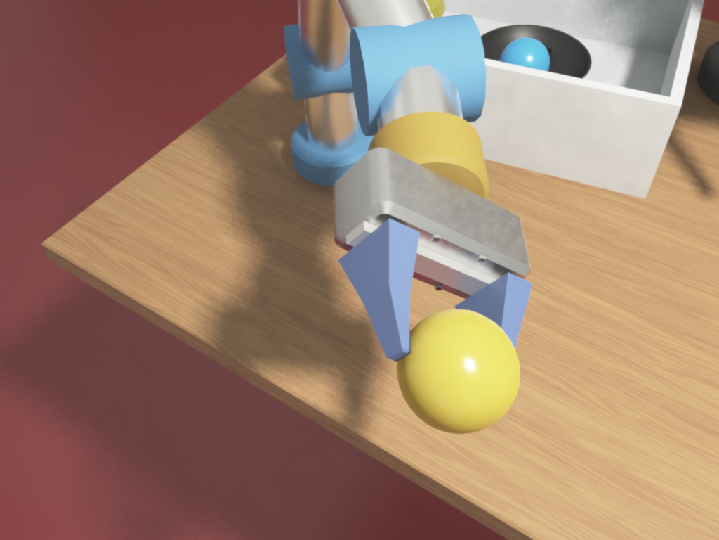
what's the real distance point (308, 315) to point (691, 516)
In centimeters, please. 35.8
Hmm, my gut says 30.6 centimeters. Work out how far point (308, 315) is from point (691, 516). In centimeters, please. 35.8
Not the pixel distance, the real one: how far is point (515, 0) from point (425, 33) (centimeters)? 58.2
